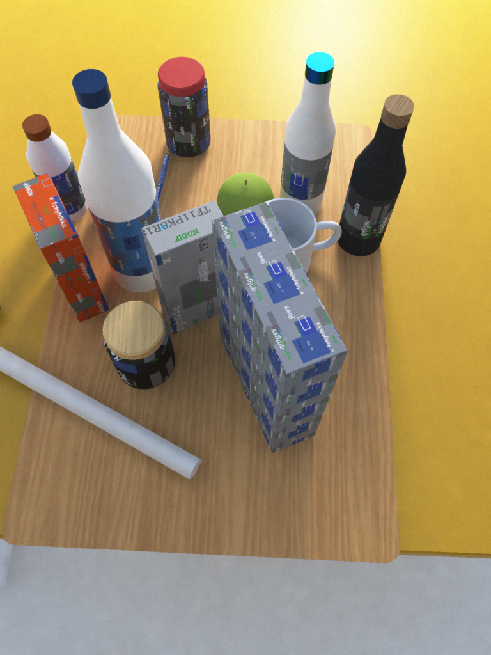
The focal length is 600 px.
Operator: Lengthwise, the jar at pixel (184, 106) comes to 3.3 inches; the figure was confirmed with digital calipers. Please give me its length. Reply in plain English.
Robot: The span of the jar at pixel (184, 106) along its longest direction is 3.3 inches.
